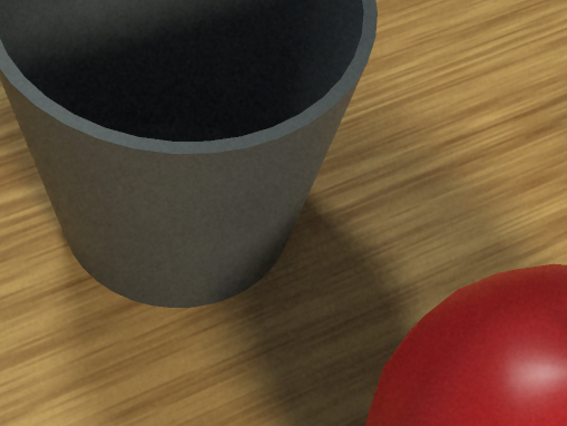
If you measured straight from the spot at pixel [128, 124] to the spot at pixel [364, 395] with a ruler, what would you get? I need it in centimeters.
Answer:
Approximately 9.6 cm
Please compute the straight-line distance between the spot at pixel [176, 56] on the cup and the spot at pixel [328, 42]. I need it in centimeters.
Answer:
Approximately 5 cm
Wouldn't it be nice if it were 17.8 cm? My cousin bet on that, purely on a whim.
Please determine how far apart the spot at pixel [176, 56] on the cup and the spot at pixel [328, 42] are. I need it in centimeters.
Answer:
Approximately 5 cm
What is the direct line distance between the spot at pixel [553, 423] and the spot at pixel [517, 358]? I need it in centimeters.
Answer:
Approximately 1.5 cm
